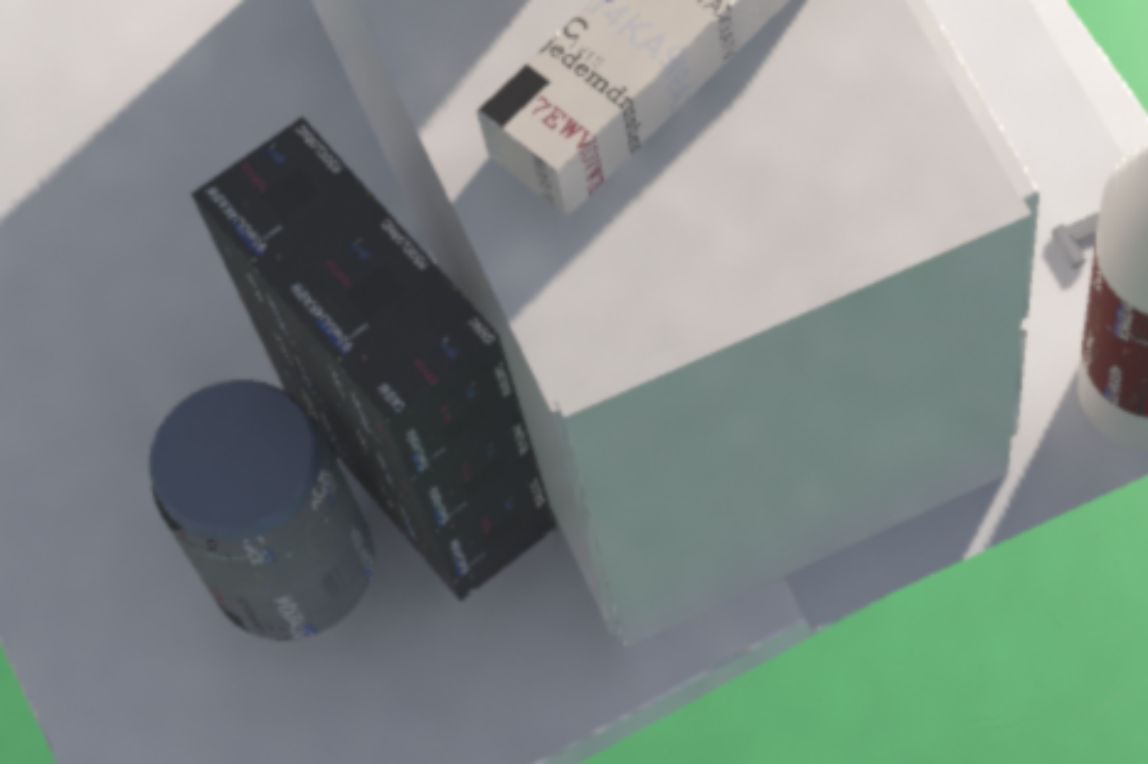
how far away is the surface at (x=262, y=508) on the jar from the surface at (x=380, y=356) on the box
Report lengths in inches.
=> That's roughly 4.3 in.
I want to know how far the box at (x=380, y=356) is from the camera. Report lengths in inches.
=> The box at (x=380, y=356) sits about 46.7 in away.
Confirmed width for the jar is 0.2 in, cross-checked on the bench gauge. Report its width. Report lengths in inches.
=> It looks closer to 3.1 in, so I'd double-check that 0.2 in.
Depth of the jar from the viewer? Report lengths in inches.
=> It's about 48.9 in away.
